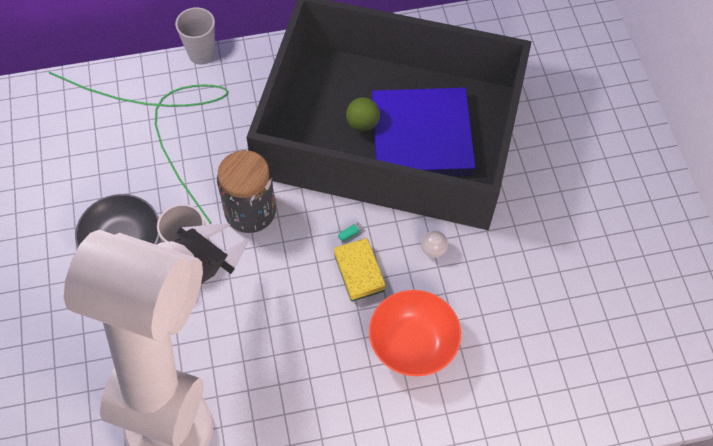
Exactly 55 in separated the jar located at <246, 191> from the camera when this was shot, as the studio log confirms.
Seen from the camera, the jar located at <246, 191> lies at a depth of 55 in.
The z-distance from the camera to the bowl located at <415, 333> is 56 in.
